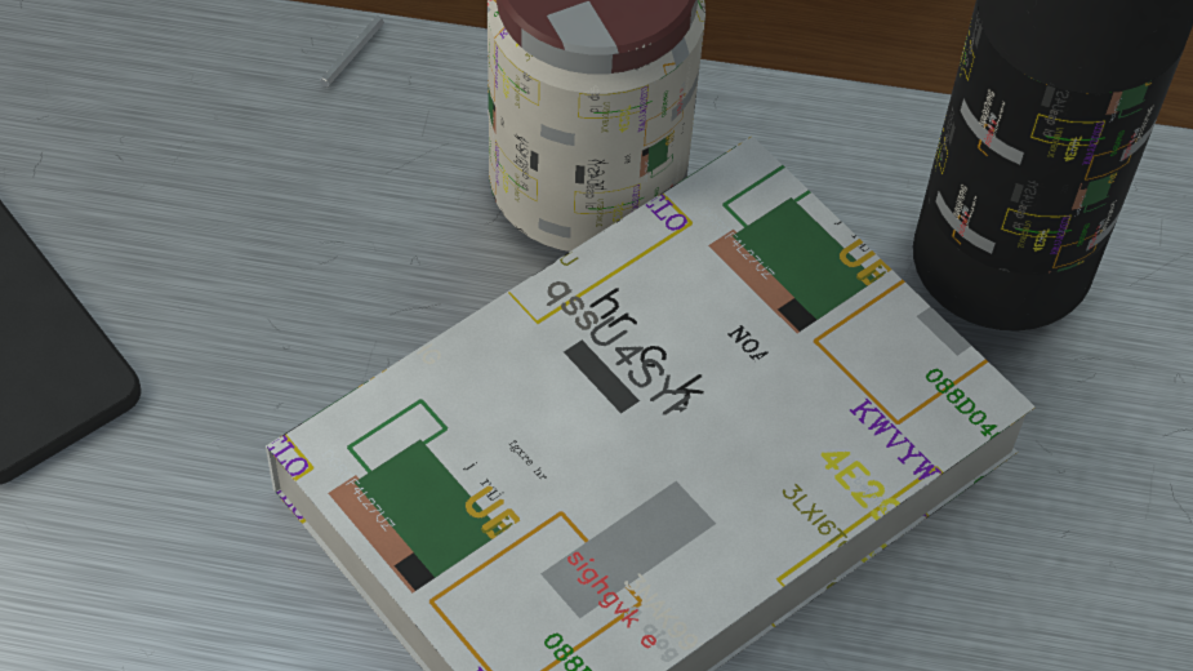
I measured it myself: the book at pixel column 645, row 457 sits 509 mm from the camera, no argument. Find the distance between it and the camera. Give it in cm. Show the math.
Distance from the camera ≈ 50.9 cm (given)
Answer: 50.9 cm
